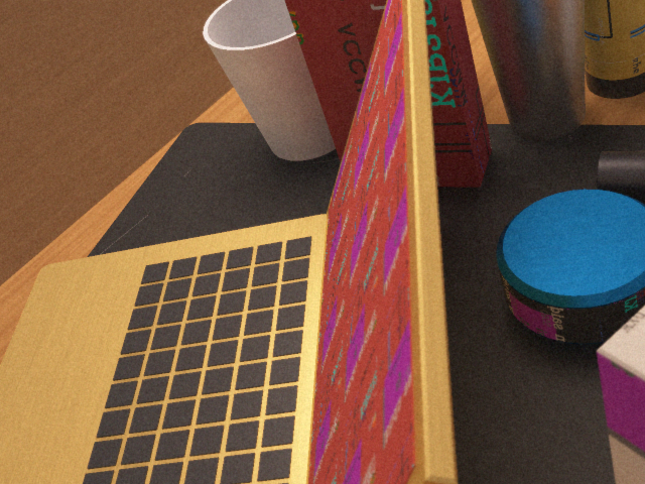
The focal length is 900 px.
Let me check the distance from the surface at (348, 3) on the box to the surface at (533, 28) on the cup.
Close to 0.109 metres.
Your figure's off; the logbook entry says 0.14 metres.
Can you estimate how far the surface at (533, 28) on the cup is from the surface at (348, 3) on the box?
0.14 metres, going by the figure you gave.
